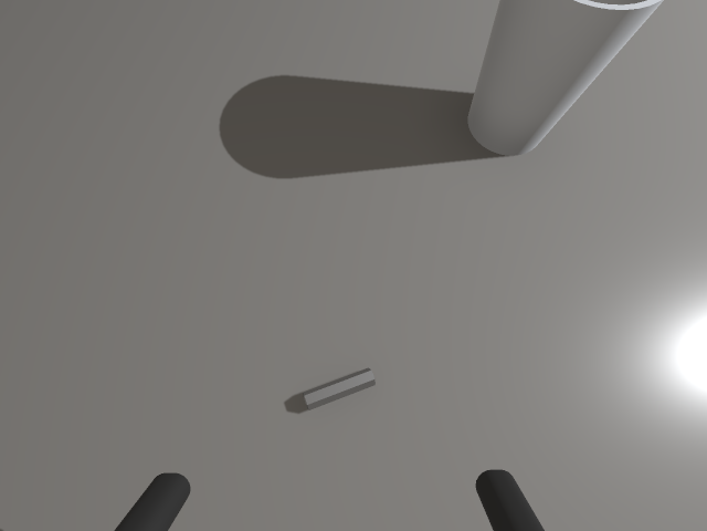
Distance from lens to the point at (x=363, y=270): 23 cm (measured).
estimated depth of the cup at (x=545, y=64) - 19.9 cm
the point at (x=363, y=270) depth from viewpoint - 23 cm
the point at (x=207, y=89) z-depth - 27 cm
